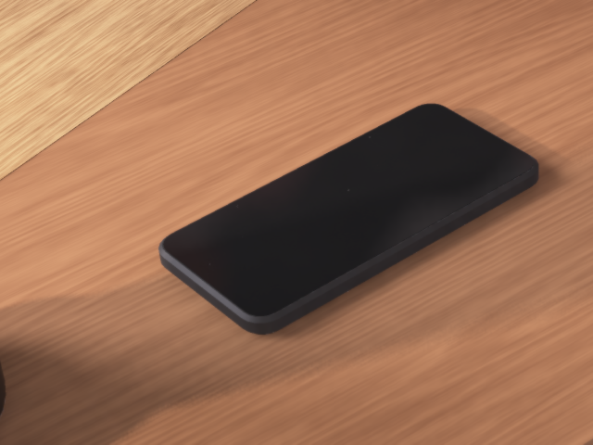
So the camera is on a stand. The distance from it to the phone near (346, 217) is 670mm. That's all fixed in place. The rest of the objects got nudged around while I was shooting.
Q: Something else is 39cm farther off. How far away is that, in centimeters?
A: 106cm
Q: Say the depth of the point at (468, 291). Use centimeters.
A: 64.1cm
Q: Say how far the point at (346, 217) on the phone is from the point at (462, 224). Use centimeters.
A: 4.4cm
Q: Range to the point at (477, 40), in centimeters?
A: 78cm
